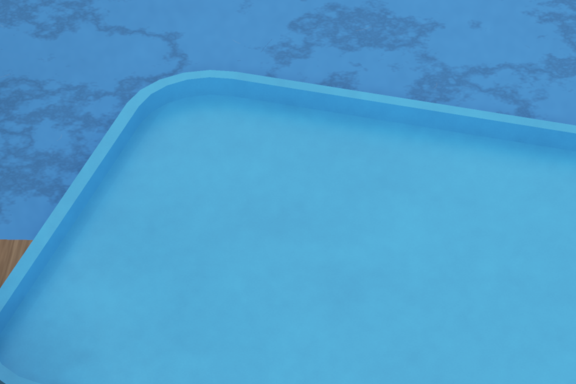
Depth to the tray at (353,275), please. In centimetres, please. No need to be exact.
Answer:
100 centimetres
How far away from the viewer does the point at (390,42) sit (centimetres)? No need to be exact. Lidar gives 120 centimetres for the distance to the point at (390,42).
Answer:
120 centimetres
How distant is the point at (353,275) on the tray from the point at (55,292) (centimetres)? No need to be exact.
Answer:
14 centimetres
